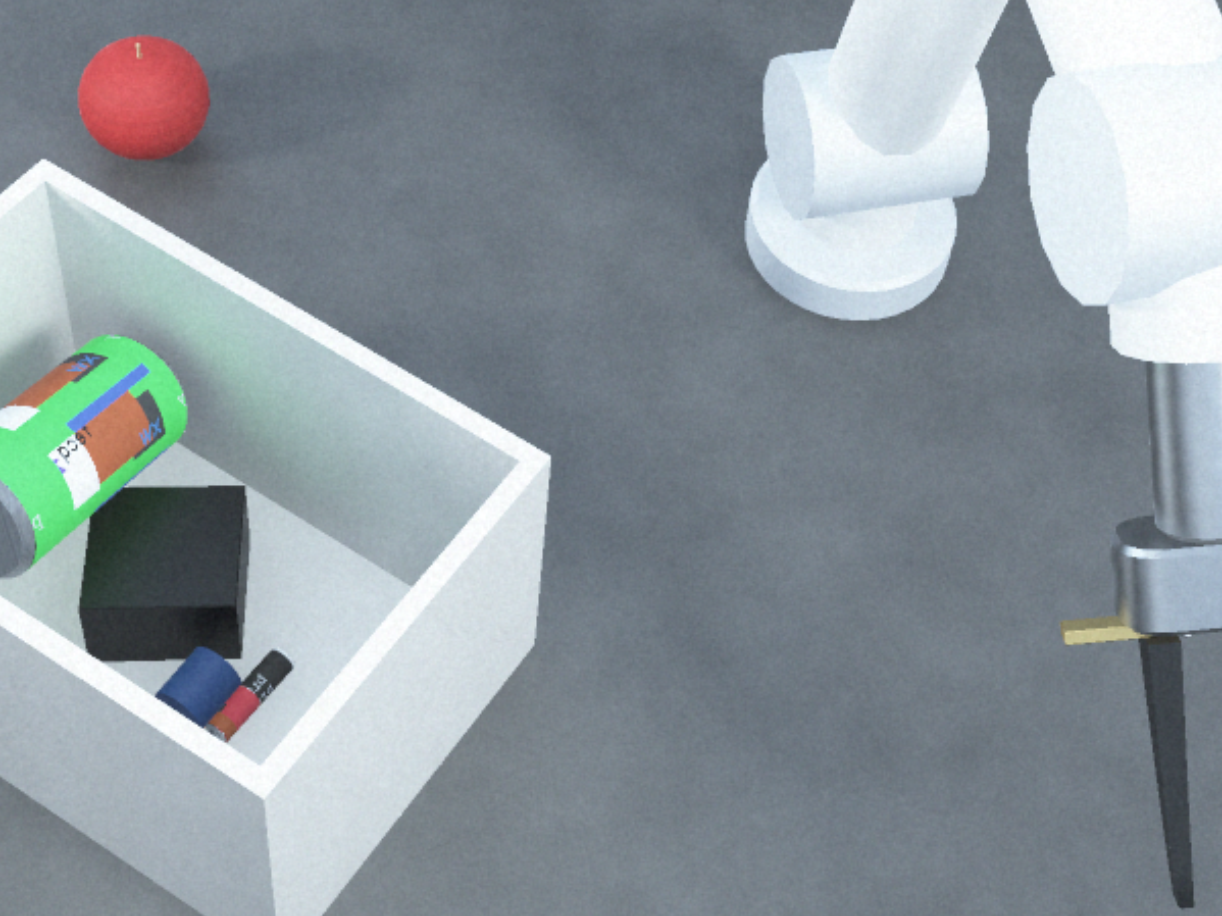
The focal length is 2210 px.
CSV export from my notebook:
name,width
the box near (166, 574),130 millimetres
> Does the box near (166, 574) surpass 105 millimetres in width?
Yes
